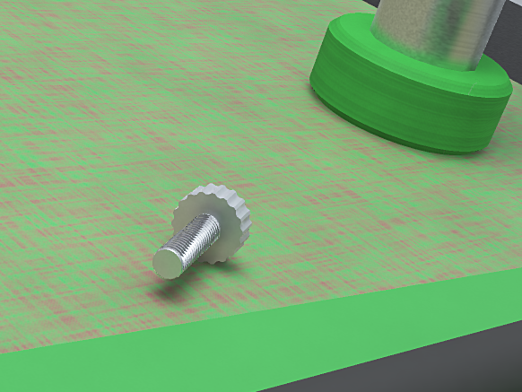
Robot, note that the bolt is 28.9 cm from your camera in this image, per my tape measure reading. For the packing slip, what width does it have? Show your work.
Depth = 28.9 cm (as stated)
Opposite edges: (174, 210), (224, 260)
Size in the image = sqrt((224 - 174)^2 + (260 - 210)^2) = 71 px
Focal length: about 1200 px
Physical size = depth * size in the image / focal length = 28.9 * 71 / 1200 = 1.7 cm
